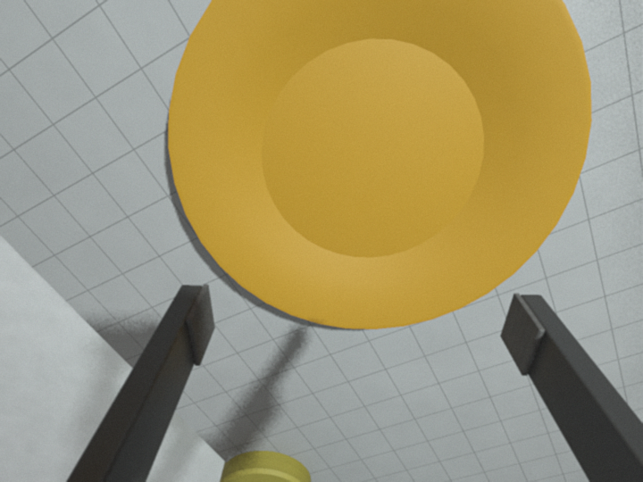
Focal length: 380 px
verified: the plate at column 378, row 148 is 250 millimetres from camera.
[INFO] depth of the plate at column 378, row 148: 250 millimetres
